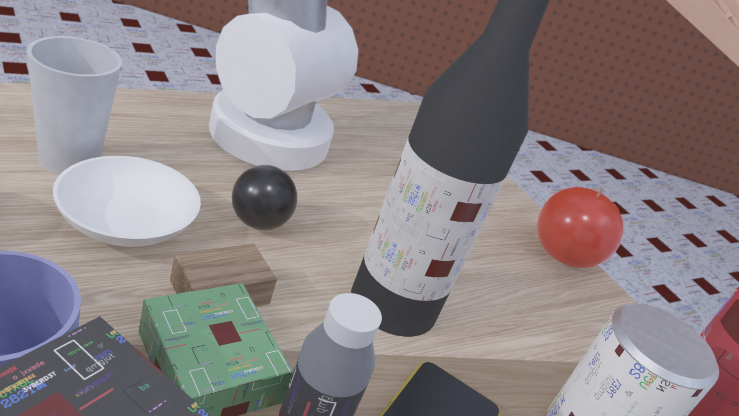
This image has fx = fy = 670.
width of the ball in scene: 5.5 cm
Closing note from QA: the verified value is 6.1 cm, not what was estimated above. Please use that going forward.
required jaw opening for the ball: 6.1 cm
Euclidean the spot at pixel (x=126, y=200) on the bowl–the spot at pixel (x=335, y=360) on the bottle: 31.5 cm
